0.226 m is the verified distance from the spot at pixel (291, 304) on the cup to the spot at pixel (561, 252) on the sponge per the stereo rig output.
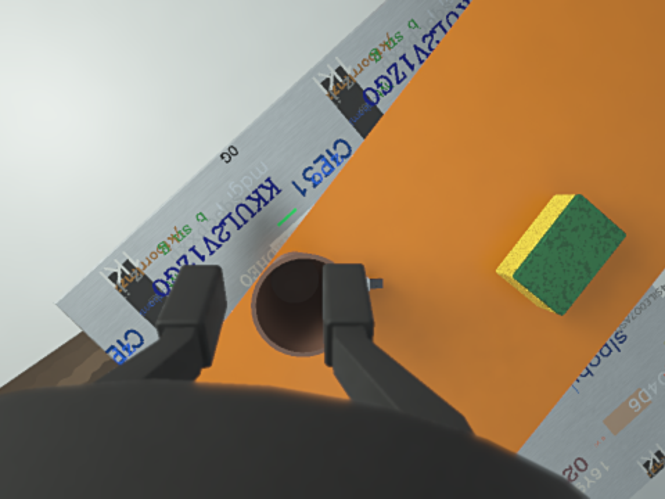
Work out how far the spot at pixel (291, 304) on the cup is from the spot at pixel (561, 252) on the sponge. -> 0.226 m
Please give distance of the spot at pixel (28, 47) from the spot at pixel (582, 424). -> 1.268 m
